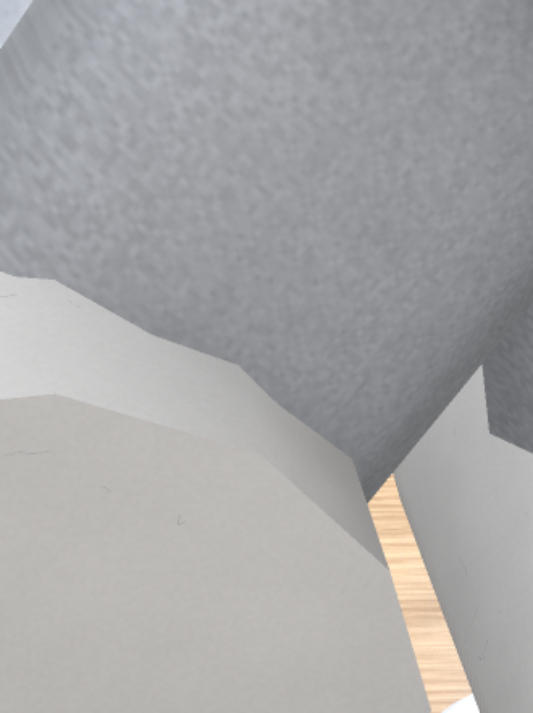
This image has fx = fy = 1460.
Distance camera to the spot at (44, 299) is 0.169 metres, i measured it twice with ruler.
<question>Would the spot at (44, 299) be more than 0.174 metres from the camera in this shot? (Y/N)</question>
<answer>N</answer>
